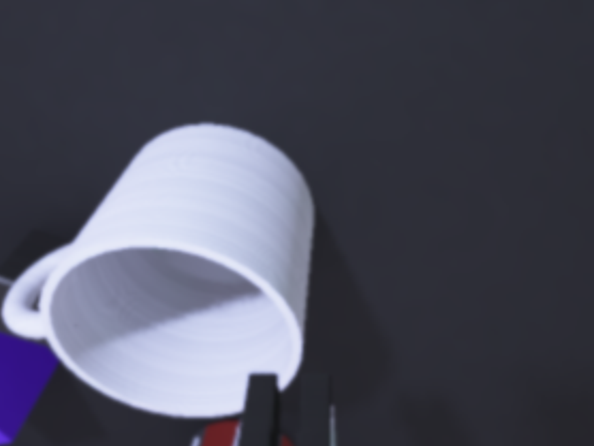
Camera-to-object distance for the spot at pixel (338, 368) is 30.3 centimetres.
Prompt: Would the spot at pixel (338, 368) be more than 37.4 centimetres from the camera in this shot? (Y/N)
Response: N.

